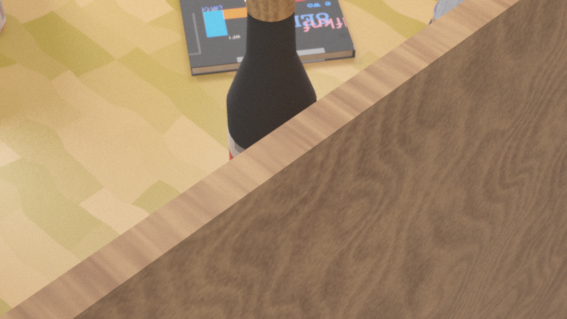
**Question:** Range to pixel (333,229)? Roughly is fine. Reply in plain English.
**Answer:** Pixel (333,229) sits about 19 inches away.

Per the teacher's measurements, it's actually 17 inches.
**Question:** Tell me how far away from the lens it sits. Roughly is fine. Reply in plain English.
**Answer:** 17 inches, as you mentioned.

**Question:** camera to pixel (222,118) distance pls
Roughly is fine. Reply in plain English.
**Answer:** The depth is 28 inches.

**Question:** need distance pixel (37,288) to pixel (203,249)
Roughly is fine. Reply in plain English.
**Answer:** 11 inches

